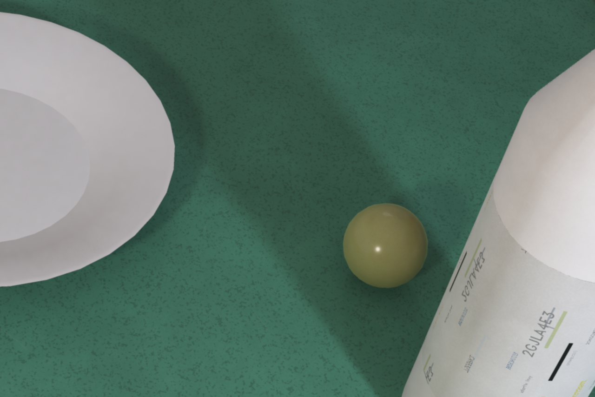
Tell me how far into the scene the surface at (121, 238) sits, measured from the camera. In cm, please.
Maybe 63.8cm.
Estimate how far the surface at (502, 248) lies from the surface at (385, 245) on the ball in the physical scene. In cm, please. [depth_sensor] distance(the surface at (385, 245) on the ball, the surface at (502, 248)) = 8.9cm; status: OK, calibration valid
The answer is 8.9cm.
